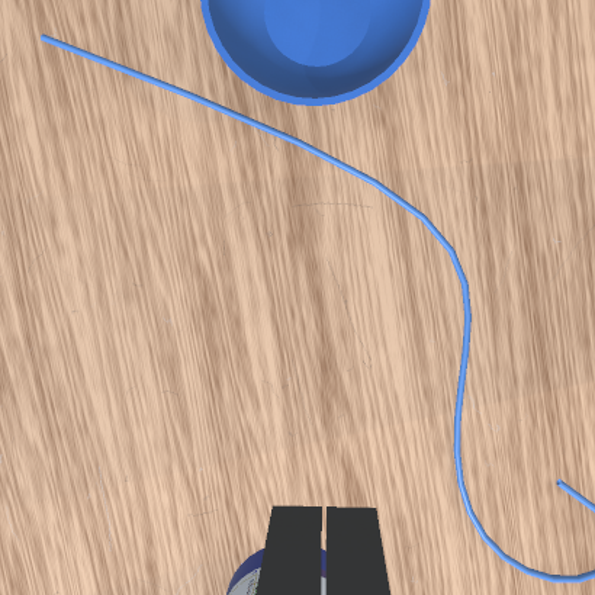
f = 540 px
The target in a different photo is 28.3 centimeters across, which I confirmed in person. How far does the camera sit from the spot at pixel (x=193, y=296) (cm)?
25.6
